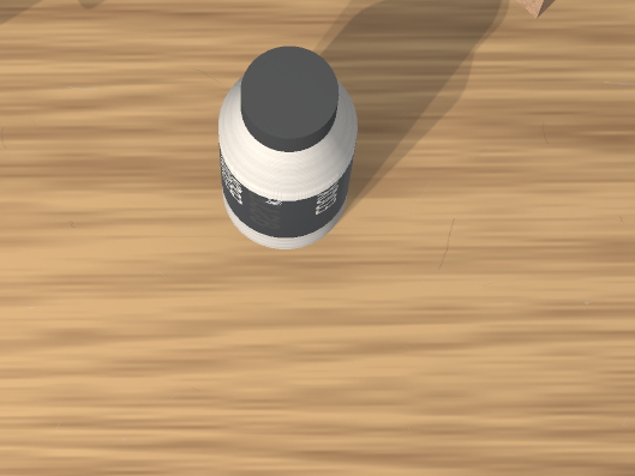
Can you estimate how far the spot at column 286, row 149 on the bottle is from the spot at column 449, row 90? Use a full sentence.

Between the spot at column 286, row 149 on the bottle and the spot at column 449, row 90, the distance is 12 cm.

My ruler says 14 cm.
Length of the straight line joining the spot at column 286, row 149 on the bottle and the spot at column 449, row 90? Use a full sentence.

Between the spot at column 286, row 149 on the bottle and the spot at column 449, row 90, the distance is 14 cm.

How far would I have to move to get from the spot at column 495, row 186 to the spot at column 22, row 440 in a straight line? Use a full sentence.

Measured point to point, the spot at column 495, row 186 and the spot at column 22, row 440 are 22 cm apart.

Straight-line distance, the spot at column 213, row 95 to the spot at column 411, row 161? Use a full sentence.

The straight-line distance between the spot at column 213, row 95 and the spot at column 411, row 161 is 9 cm.

